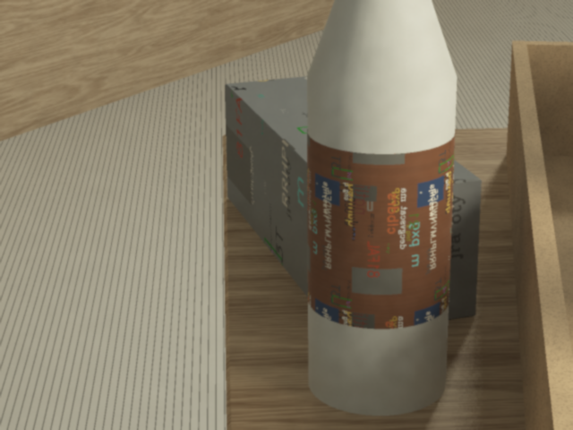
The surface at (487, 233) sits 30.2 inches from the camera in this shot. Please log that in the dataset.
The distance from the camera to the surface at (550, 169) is 33.7 inches.
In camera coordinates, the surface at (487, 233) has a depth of 30.2 inches.
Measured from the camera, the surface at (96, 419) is 88.3 inches away.
